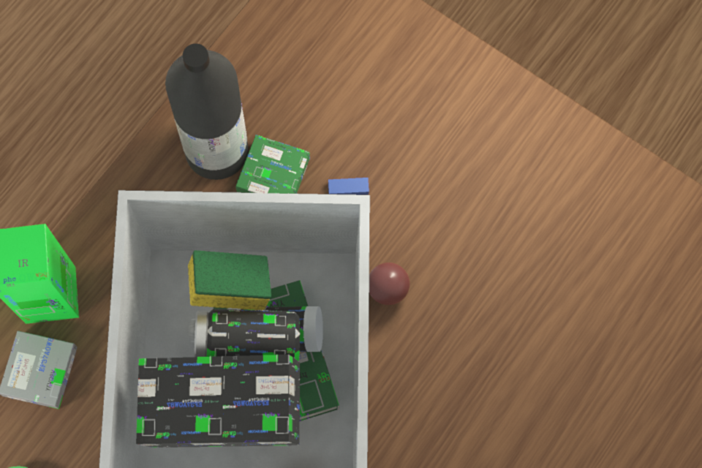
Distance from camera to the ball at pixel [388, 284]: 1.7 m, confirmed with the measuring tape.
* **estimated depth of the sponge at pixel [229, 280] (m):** 1.56
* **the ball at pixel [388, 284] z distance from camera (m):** 1.7
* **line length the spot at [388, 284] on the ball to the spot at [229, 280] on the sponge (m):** 0.24
